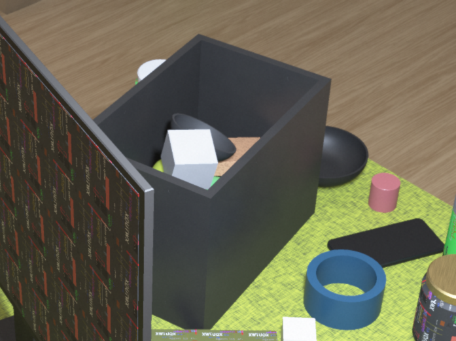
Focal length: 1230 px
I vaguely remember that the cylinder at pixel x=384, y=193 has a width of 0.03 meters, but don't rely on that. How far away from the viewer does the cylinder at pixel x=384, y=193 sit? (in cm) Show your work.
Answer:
Real size: about 3.9 cm
Endpoints: (369, 190), (398, 195)
Size in the image = sqrt((398 - 369)^2 + (195 - 190)^2) = 29 px
Depth = focal length * real size / size in the image = 1230 * 3.9 / 29 = 165.4 cm
